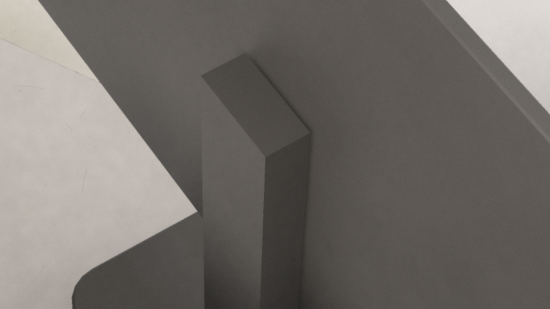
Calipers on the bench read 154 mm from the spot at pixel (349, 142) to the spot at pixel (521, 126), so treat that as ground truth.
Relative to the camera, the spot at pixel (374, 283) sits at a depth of 835 mm.
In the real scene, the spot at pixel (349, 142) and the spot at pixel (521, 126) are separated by 154 mm, point to point.
